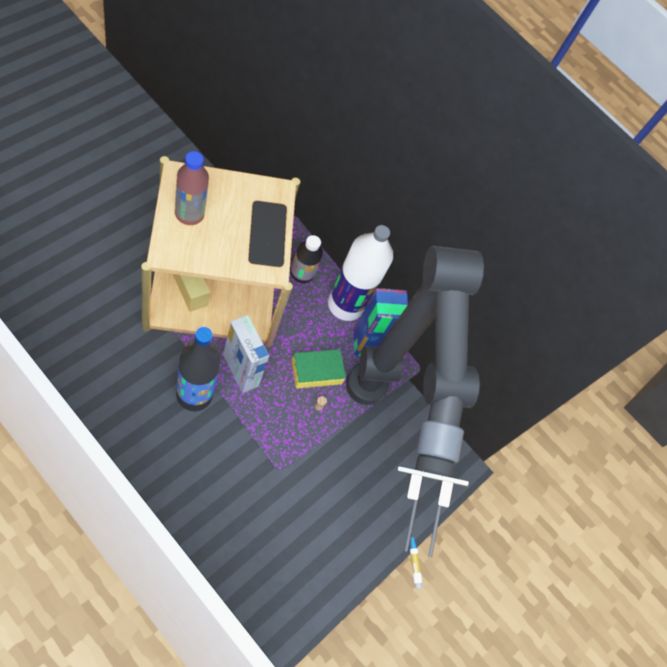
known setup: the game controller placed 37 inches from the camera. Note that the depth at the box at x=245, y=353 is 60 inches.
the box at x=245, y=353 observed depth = 60 inches
